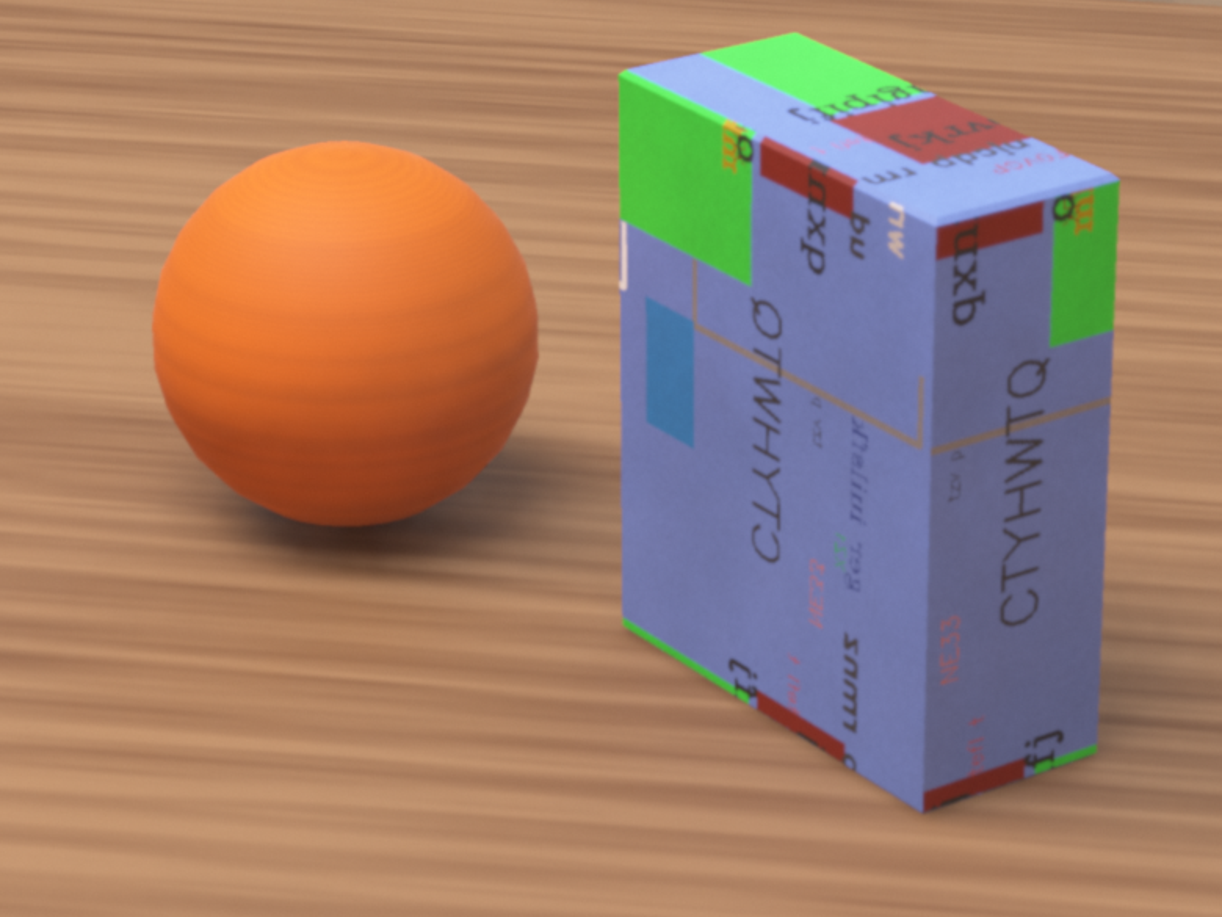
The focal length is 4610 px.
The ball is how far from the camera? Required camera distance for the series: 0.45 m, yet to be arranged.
0.655 m
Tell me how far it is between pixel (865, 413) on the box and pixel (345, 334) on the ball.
0.096 m
